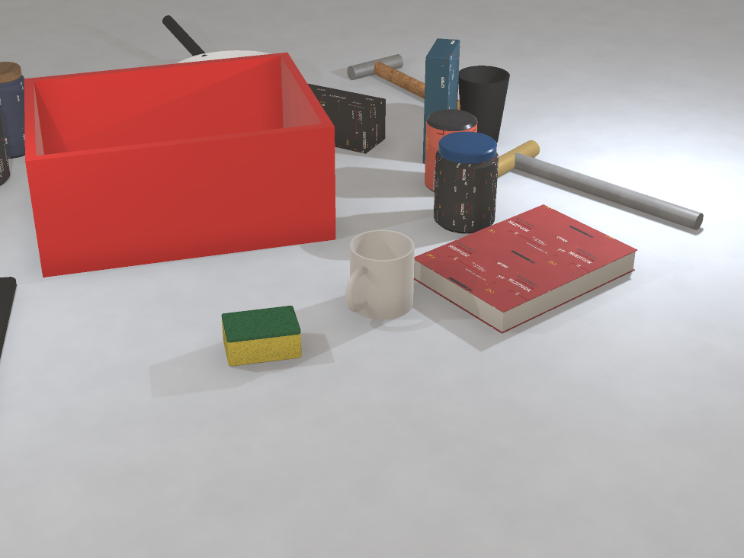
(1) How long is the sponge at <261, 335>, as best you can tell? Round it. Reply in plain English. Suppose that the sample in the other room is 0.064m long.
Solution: The span of the sponge at <261, 335> along its longest direction is 0.1m.
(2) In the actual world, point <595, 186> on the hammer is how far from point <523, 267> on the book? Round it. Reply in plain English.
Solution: The 3D distance between point <595, 186> on the hammer and point <523, 267> on the book comes to 0.3m.
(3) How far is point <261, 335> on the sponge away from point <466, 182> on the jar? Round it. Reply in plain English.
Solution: The distance from point <261, 335> on the sponge to point <466, 182> on the jar is 0.4m.
